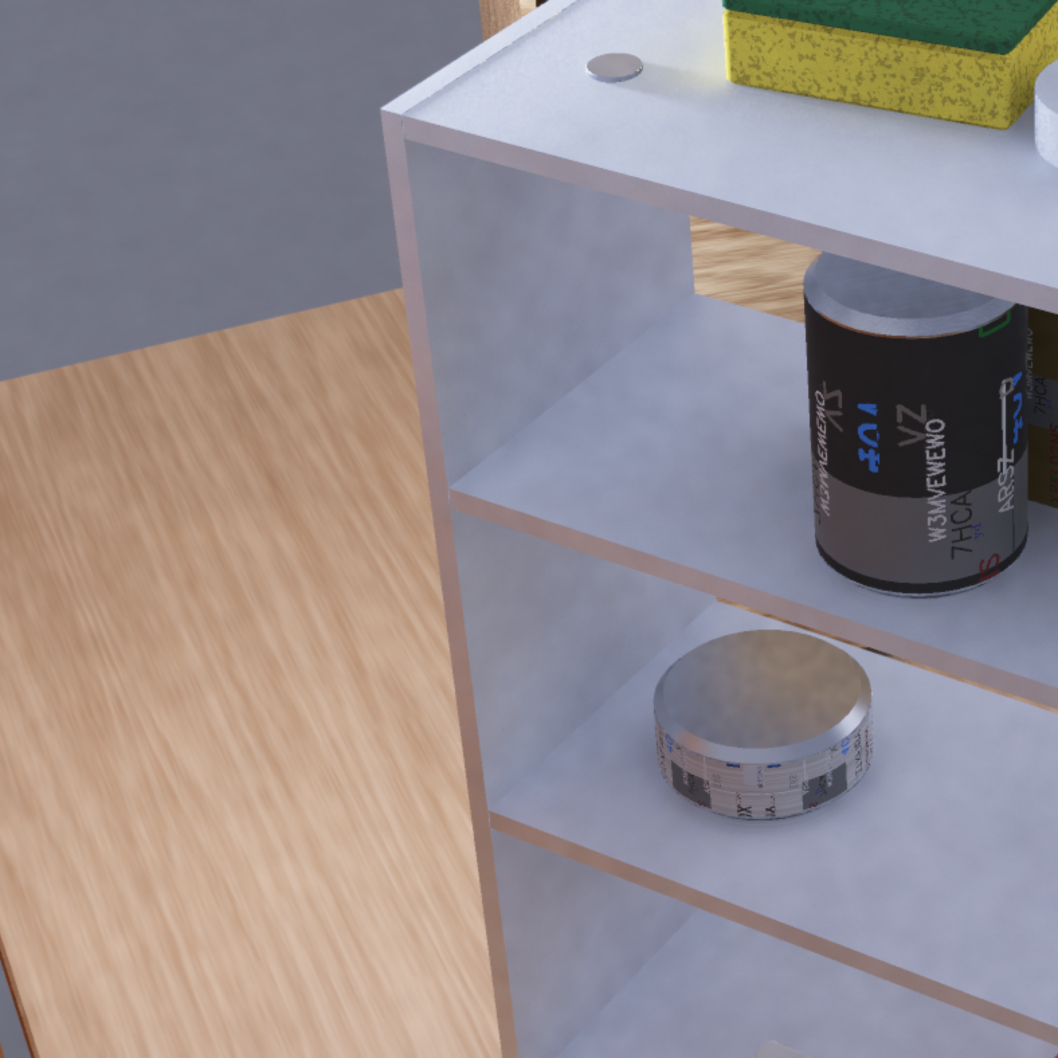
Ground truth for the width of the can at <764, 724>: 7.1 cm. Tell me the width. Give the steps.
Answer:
Real size ≈ 7.1 cm (from the question)
No estimate is needed, so the answer is 7.1 cm.
